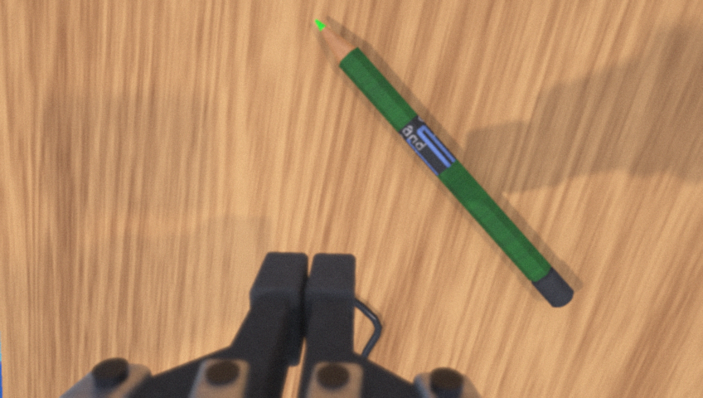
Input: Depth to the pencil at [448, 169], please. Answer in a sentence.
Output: Relative to the camera, the pencil at [448, 169] sits at a depth of 15.3 cm.
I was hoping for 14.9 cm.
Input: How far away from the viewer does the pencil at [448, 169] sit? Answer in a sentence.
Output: Along the camera's viewing axis, the pencil at [448, 169] is 15.3 cm out.
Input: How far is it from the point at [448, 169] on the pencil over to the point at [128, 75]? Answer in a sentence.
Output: Going straight from the point at [448, 169] on the pencil to the point at [128, 75] covers 12.2 cm.
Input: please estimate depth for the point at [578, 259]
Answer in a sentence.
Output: The camera is separated from the point at [578, 259] by 15.9 cm.
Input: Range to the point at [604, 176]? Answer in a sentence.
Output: The z-distance from the camera to the point at [604, 176] is 15 cm.
